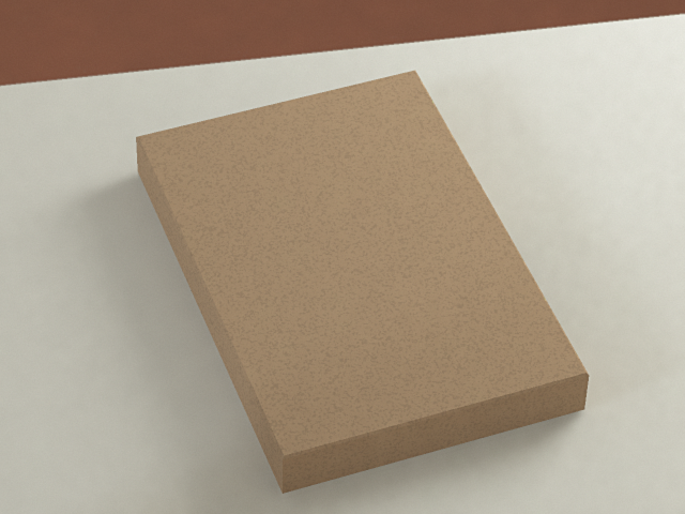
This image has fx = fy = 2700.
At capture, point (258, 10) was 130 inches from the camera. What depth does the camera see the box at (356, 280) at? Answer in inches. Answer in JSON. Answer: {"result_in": 42.5}
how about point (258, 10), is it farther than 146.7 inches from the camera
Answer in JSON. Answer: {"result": false}
